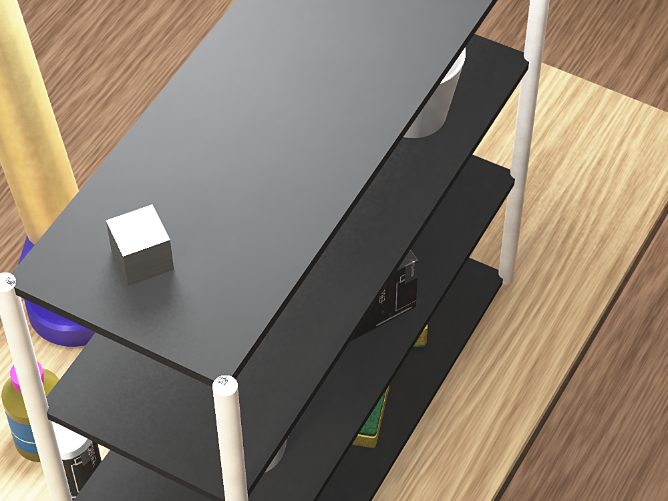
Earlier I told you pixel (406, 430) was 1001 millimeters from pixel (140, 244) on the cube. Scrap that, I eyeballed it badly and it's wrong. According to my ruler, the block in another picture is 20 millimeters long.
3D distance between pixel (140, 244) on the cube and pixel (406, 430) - 579 millimeters
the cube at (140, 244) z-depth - 1154 millimeters
